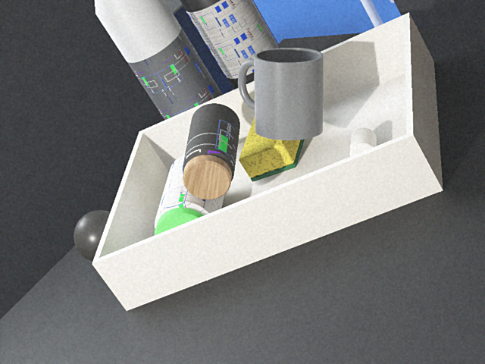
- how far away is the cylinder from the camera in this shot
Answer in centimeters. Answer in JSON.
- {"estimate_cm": 133}
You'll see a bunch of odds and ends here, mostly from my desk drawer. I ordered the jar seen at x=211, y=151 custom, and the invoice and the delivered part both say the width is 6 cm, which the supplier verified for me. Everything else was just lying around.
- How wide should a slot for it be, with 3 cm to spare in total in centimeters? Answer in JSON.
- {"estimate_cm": 9}
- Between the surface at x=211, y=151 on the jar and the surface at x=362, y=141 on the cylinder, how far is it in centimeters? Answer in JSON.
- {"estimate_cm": 17}
